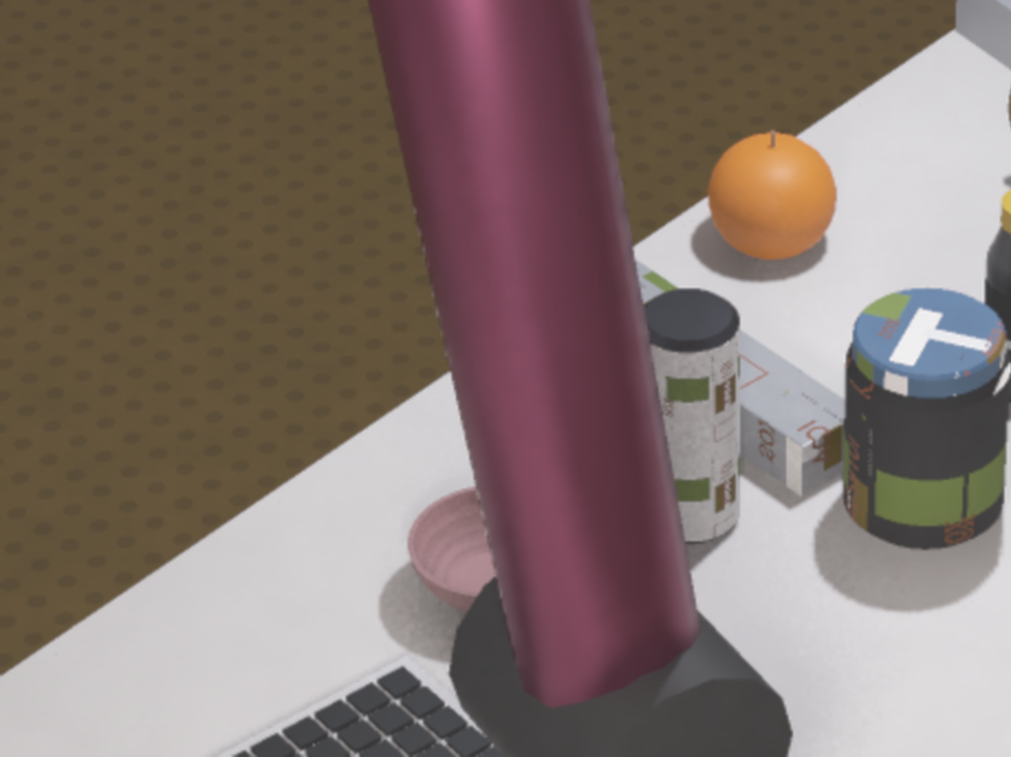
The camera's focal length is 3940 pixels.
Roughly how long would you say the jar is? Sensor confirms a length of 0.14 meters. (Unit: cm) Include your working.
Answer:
Real span = 14.0 cm (as stated)
There's nothing to calculate: the length is 14.0 cm.
